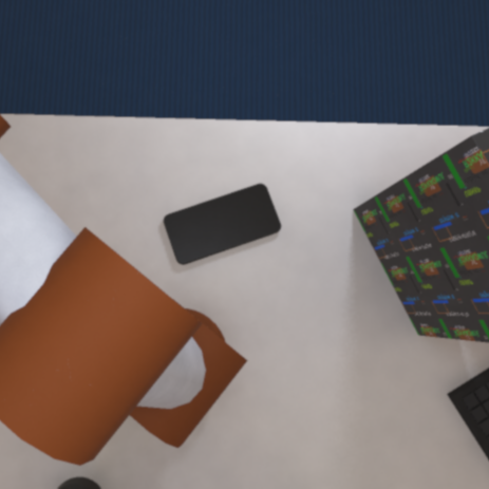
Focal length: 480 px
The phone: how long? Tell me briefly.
Looks like 15.6cm.
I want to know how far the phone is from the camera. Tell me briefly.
68.8cm or so.
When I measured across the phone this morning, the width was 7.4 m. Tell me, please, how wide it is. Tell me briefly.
About 7.4cm, going by the photo. Is 7.4 m a typo?
